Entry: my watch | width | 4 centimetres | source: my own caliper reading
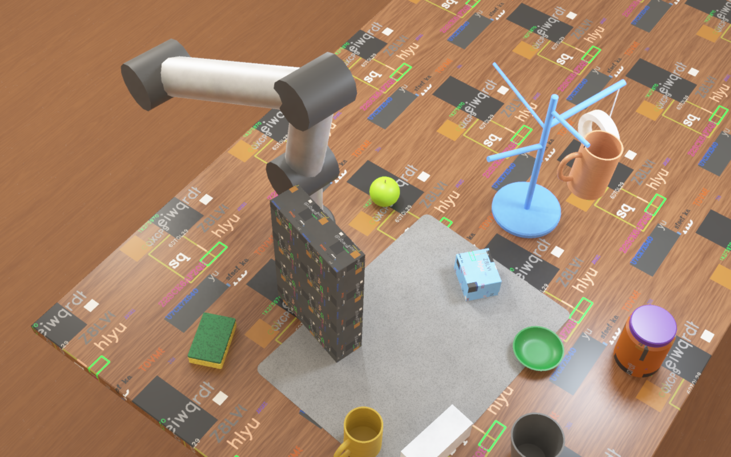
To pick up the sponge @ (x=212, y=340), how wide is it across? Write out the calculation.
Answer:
Distance ≈ 178.4 cm
Endpoints: (195, 334), (229, 346)
Size in the image = √((229 - 195)² + (346 - 334)²) = 36 px
Focal length ≈ 960 px
Physical size = distance × size in the image / focal length = 178.4 × 36 / 960 = 6.7 cm
